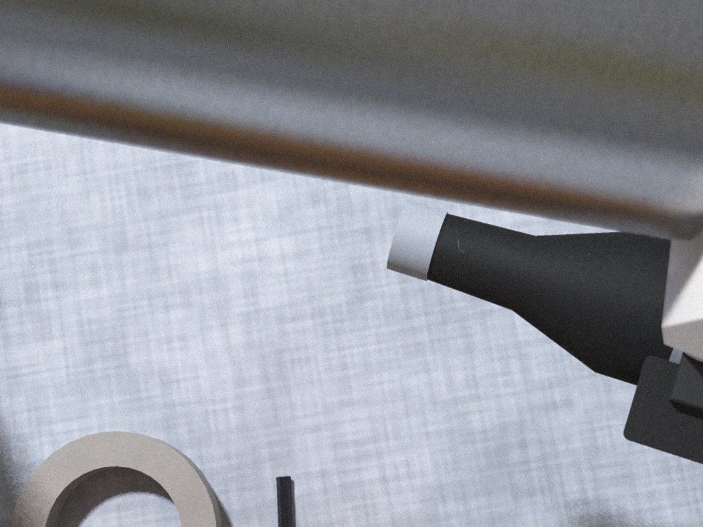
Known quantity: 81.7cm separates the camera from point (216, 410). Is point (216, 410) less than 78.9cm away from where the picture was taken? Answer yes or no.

No.

